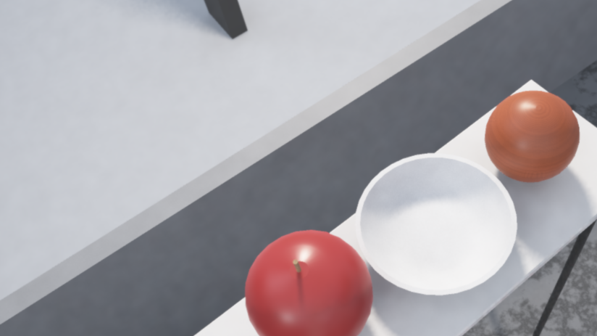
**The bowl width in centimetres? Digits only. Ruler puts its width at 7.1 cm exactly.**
7.1

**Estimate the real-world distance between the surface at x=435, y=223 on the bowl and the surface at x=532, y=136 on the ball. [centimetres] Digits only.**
6

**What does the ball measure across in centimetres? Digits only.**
4.1

